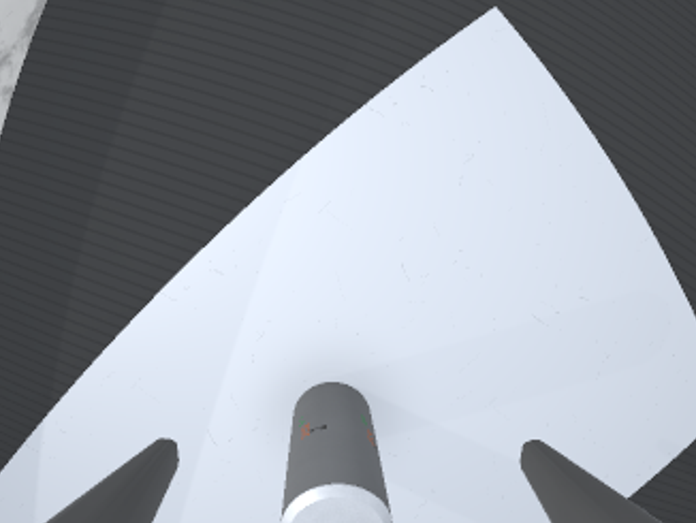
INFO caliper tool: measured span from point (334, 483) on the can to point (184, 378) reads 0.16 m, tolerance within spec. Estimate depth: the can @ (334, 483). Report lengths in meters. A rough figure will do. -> Around 0.21 m
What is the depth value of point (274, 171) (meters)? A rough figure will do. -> Around 0.32 m
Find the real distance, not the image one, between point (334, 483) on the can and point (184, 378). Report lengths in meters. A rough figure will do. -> 0.16 m
